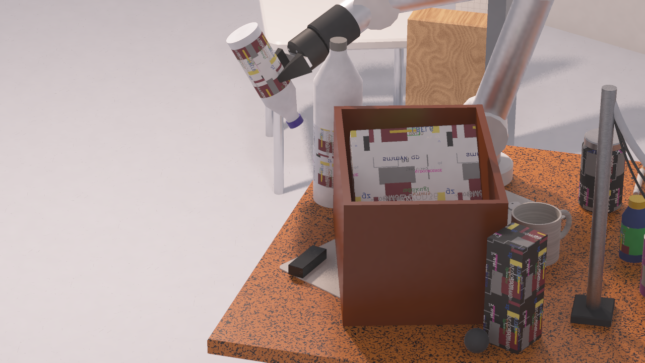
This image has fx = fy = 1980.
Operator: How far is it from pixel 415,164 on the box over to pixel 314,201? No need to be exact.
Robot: Approx. 0.4 m
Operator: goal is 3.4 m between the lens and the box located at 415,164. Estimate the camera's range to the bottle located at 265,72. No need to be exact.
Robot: Approx. 3.6 m
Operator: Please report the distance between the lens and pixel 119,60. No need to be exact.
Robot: Approx. 6.4 m
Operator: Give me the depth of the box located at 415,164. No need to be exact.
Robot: Approx. 3.2 m
